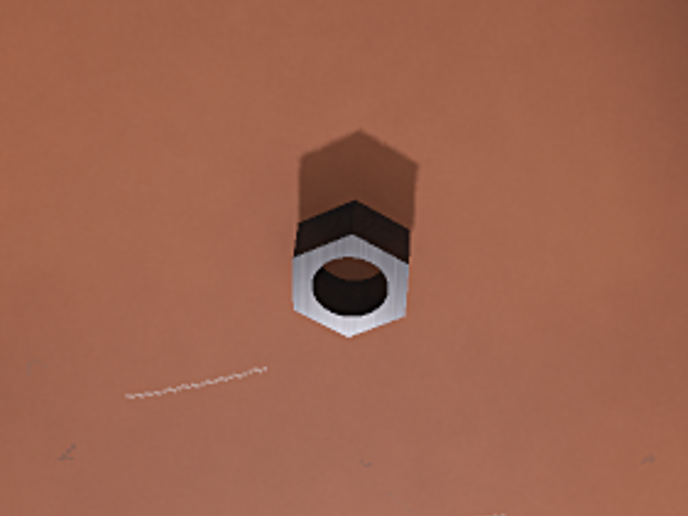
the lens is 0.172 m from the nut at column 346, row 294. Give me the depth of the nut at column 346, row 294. 0.172 m
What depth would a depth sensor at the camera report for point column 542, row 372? 0.184 m
